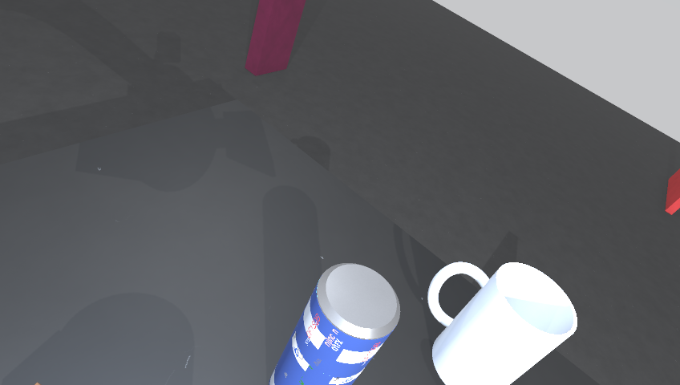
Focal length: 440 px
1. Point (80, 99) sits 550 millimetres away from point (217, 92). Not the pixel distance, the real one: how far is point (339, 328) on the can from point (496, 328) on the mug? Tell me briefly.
I get 158 millimetres.
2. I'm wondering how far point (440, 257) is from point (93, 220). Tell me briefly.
It comes to 1435 millimetres.
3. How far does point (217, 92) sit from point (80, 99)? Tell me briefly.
550 millimetres
